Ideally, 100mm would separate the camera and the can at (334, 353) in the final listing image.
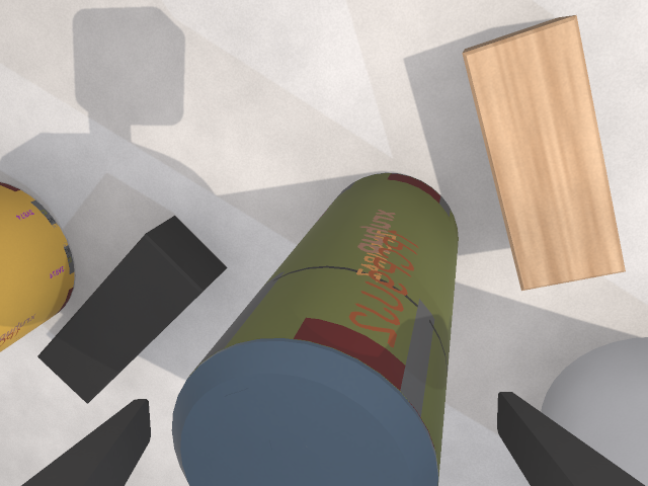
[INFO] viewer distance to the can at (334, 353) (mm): 95
